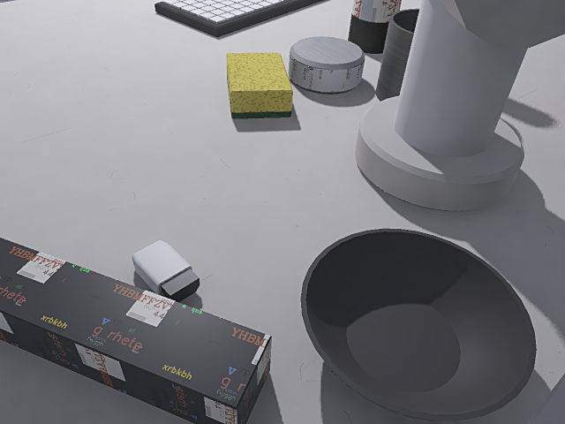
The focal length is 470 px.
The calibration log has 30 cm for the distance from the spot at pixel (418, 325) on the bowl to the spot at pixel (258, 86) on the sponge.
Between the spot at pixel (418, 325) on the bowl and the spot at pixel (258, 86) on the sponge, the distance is 30 cm.
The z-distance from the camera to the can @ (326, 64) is 52.9 cm.
